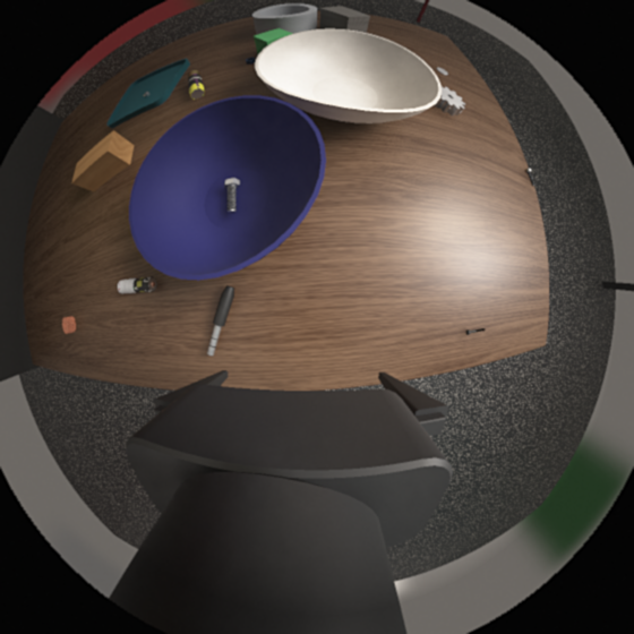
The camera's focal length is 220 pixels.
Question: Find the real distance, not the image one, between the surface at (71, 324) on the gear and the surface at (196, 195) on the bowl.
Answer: 10.5 inches

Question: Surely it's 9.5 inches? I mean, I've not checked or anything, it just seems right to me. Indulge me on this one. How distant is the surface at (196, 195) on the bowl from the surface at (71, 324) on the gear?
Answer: 10.5 inches

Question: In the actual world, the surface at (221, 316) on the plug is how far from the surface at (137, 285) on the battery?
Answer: 3.9 inches

